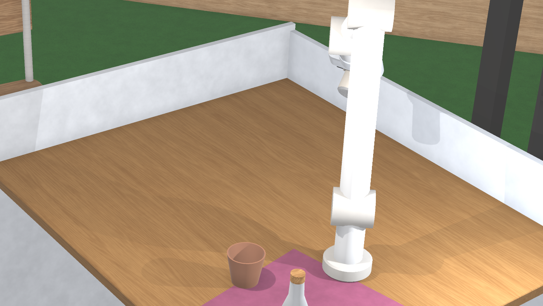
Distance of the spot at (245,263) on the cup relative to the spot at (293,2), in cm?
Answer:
346 centimeters
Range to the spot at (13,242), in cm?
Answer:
317 centimeters
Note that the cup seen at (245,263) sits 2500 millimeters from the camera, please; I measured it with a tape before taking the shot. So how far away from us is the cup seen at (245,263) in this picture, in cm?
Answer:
250 centimeters
